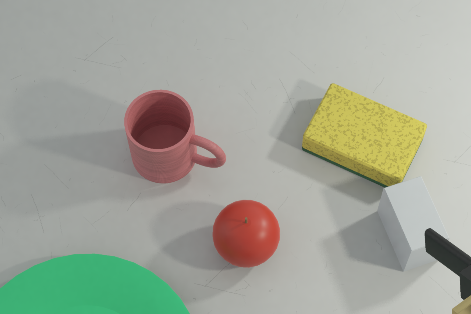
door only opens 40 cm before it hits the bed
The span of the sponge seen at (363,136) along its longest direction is 11.1 cm.
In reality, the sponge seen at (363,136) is 7.8 cm wide.
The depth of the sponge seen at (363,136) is 115.3 cm.
